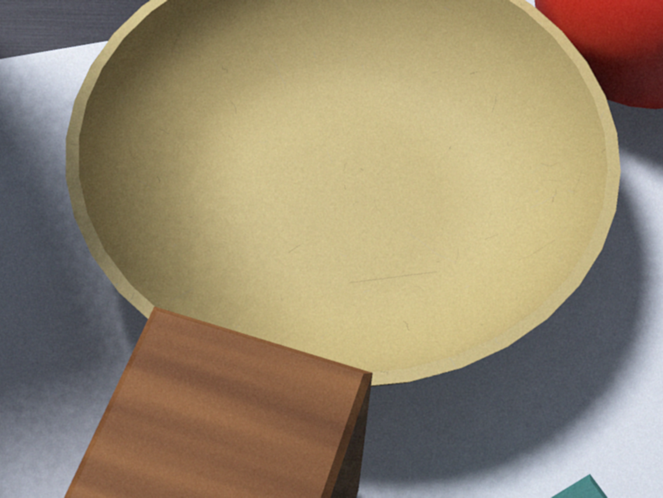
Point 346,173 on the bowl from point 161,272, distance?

~5.8 cm

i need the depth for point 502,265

~27.4 cm

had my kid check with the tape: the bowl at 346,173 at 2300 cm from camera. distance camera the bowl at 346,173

That 2300 cm doesn't fit this picture. I'd estimate 29.4 cm.

